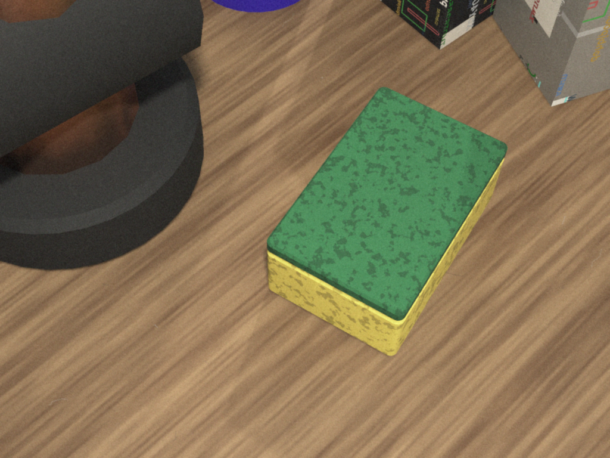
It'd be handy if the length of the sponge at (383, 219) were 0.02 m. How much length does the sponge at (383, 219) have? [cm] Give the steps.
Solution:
Depth: about 37.3 cm
Endpoints: (319, 316), (443, 114)
Size in the image = sqrt((443 - 319)^2 + (316 - 114)^2) = 237 px
Focal length: about 950 px
Physical size = depth * size in the image / focal length = 37.3 * 237 / 950 = 9.3 cm
